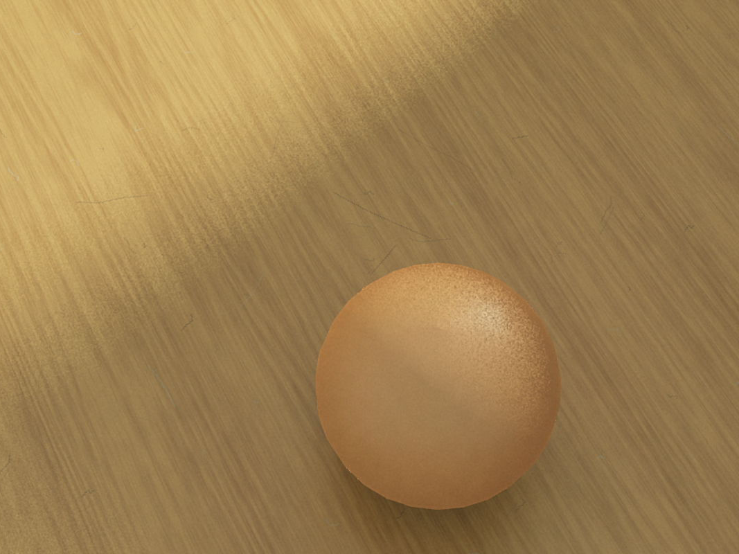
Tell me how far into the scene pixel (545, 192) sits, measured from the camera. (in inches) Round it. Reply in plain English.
Pixel (545, 192) is at a depth of 16 inches.

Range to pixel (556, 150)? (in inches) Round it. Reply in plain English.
The depth of pixel (556, 150) is 16 inches.

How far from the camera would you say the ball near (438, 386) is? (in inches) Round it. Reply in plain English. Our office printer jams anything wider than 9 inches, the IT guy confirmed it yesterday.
The range from the camera to the ball near (438, 386) is 12 inches.

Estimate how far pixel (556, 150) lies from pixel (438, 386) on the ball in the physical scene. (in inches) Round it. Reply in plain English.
Taking depth into account, pixel (438, 386) on the ball and pixel (556, 150) are 5 inches apart.

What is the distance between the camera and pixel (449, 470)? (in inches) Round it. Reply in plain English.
The z-distance from the camera to pixel (449, 470) is 12 inches.

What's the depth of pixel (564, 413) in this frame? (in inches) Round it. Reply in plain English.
Relative to the camera, pixel (564, 413) sits at a depth of 14 inches.

